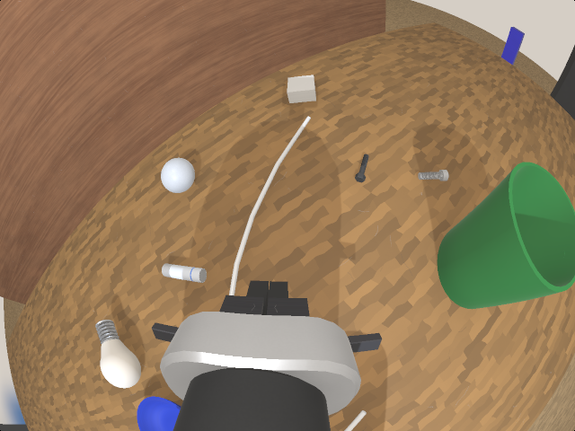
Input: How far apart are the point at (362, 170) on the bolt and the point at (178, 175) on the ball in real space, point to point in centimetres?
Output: Roughly 19.9 centimeters in a straight line.
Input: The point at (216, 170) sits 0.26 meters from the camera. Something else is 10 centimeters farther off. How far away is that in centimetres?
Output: That would be 36 centimeters.
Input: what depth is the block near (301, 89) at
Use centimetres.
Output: The depth is 27 centimeters.
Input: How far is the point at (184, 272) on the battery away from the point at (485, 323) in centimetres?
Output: I get 29.3 centimeters.
